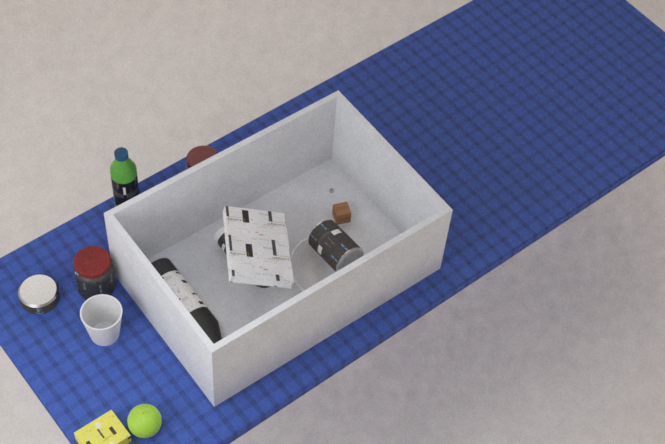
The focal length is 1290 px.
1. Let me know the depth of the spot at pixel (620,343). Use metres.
3.49 meters
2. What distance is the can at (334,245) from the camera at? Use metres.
2.74 meters
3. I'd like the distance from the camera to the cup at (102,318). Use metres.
2.73 meters
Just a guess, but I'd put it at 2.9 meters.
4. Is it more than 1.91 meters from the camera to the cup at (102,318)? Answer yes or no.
yes
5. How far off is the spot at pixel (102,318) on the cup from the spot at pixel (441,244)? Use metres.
0.74 meters
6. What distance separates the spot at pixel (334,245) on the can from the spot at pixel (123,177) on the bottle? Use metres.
0.49 meters
